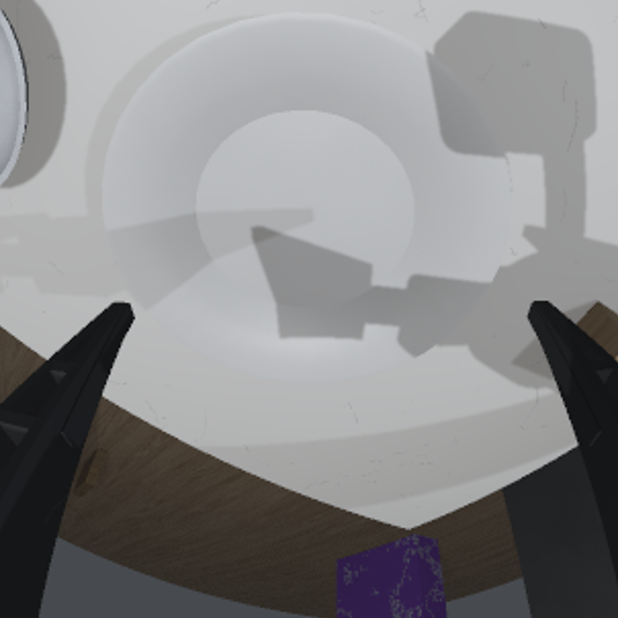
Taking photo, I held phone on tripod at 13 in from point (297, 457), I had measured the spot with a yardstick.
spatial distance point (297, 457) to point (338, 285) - 7 in
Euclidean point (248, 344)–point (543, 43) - 8 in
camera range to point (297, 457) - 13 in
